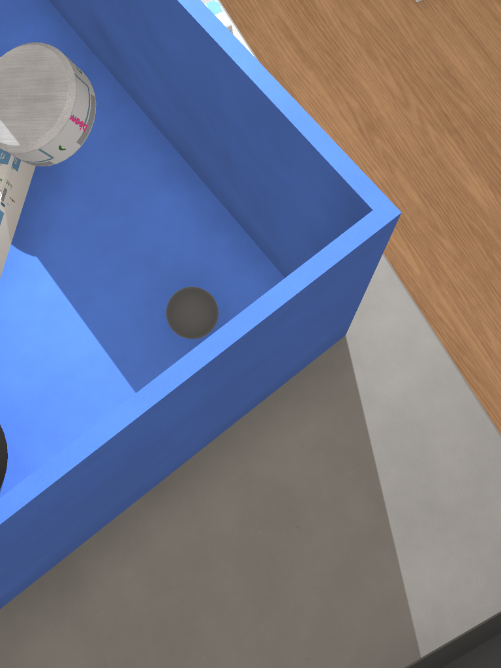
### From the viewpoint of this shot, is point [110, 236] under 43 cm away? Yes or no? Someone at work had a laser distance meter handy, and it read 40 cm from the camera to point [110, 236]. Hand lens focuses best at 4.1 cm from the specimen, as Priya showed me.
yes

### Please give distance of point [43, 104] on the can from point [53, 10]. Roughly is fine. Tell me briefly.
16 cm

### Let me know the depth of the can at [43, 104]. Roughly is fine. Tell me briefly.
35 cm from the camera.

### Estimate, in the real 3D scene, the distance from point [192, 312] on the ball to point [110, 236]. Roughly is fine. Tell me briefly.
I get 10 cm.

